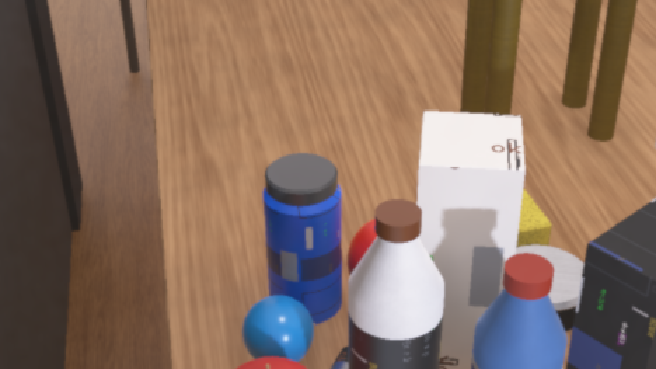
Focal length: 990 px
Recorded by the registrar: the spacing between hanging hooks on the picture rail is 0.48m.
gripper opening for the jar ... 0.059m
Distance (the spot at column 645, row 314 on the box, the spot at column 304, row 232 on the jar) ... 0.259m
